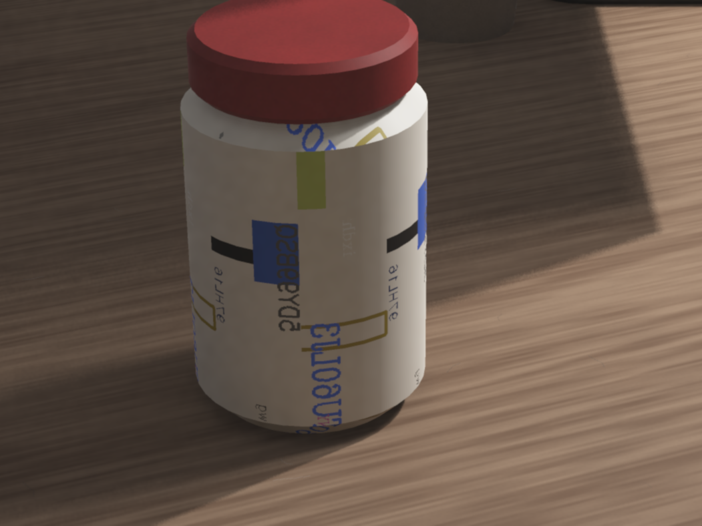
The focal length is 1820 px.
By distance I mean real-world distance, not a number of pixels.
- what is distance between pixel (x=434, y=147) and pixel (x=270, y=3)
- Approx. 17.8 centimeters
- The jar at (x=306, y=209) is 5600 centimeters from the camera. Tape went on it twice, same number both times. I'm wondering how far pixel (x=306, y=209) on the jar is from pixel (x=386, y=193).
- Approx. 2 centimeters
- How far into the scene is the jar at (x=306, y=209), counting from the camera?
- Roughly 42.8 centimeters. The 5600 centimeters figure must have the wrong number or unit.
